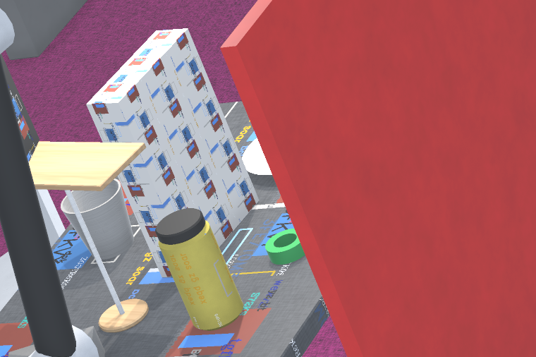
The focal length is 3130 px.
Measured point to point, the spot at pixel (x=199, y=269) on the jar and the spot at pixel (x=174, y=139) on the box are 0.23 metres apart.
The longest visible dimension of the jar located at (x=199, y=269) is 0.16 metres.
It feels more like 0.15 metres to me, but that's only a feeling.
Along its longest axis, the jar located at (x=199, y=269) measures 0.16 metres.
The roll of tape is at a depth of 4.03 metres.
